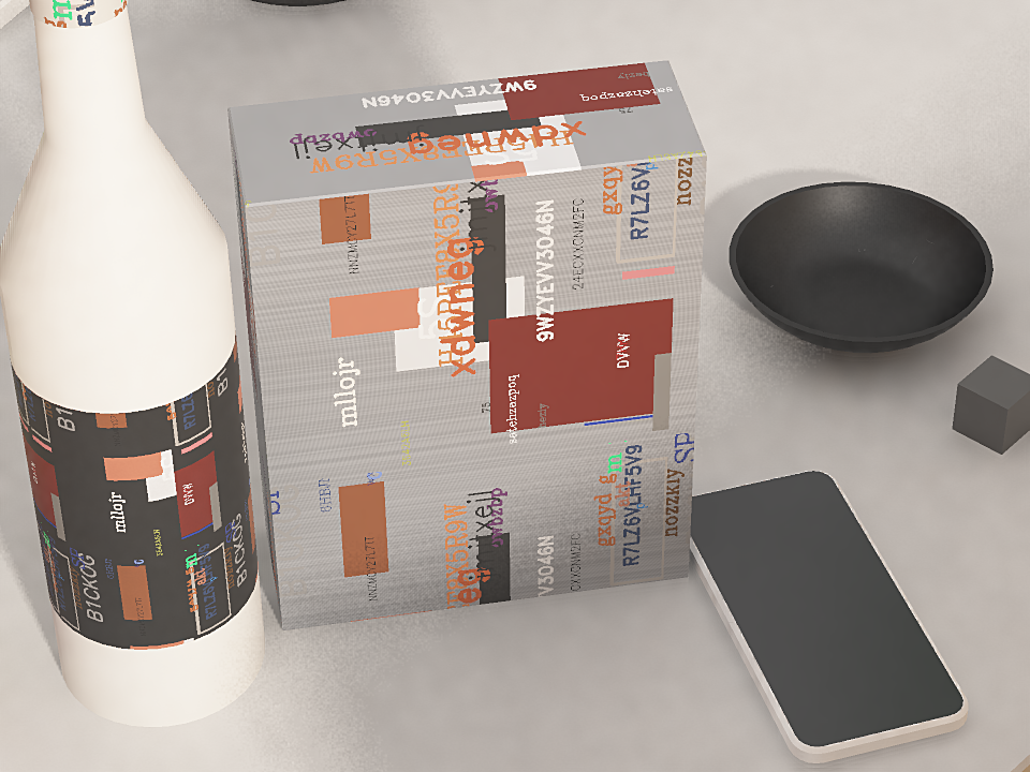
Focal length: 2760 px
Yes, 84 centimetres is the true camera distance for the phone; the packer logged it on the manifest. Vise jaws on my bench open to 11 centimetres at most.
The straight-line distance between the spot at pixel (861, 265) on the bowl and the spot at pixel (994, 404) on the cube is 10.2 centimetres.
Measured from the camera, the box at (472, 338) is 78.6 centimetres away.
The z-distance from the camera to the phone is 84 centimetres.
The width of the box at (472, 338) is 13 centimetres.
